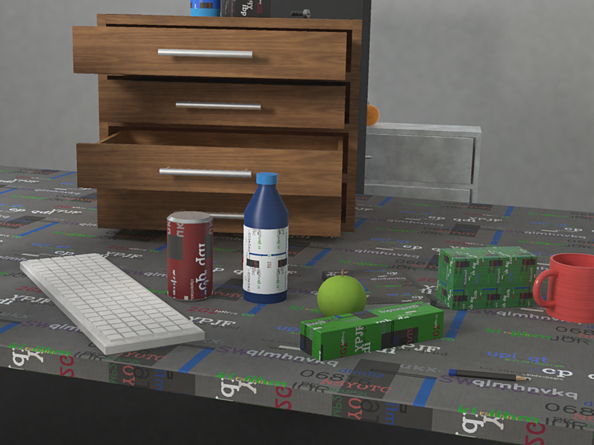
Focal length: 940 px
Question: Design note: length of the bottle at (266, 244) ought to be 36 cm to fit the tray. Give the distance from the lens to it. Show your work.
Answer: Physical size ≈ 19.0 cm
Opposite edges: (265, 303), (266, 172)
Size in the image = √((266 - 265)² + (303 - 172)²) = 131 px
Depth = focal length × physical size / size in the image = 940 × 19.0 / 131 = 136.3 cm
